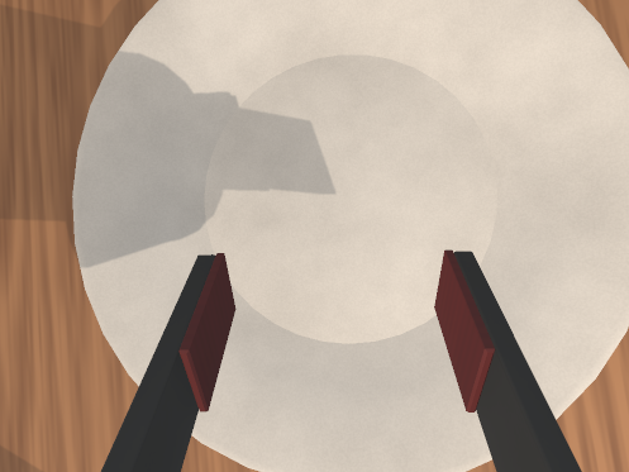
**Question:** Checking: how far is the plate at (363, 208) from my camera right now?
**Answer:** 16.4 cm.

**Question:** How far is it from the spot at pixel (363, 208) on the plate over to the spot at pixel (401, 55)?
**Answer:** 6.6 cm.

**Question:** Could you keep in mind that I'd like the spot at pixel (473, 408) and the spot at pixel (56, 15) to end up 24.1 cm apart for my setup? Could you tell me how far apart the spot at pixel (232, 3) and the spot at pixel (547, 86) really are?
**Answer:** 12.8 cm.

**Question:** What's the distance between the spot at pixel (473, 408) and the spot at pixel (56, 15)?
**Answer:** 23.8 cm.

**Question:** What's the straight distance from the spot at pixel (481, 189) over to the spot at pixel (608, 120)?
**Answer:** 4.7 cm.

